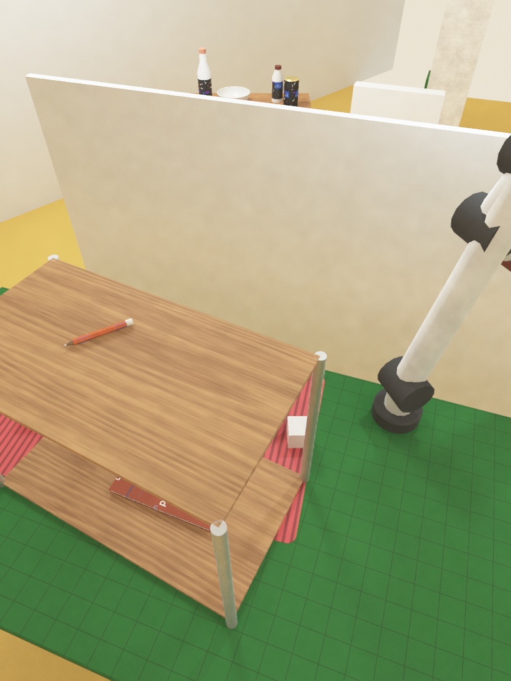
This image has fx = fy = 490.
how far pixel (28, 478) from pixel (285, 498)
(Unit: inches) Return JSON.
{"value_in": 17.8}
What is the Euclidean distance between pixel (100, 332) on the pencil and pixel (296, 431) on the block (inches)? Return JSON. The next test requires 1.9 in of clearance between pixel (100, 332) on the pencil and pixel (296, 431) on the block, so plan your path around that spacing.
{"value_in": 15.8}
